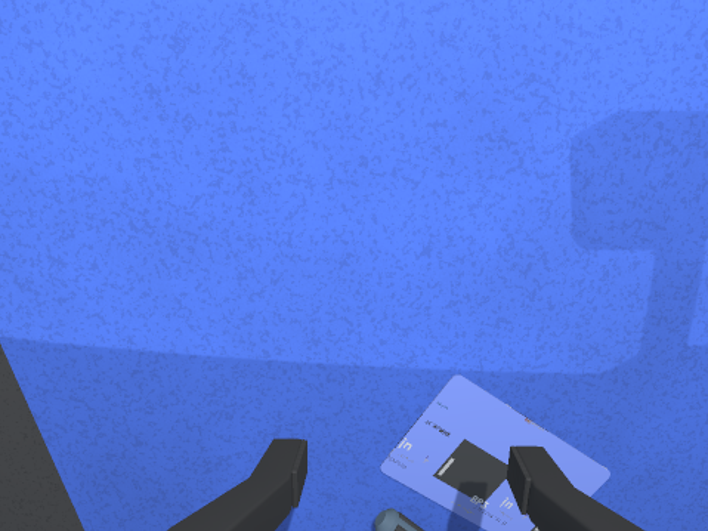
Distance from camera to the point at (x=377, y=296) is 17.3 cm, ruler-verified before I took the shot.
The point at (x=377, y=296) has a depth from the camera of 17.3 cm.
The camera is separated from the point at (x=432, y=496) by 19.1 cm.
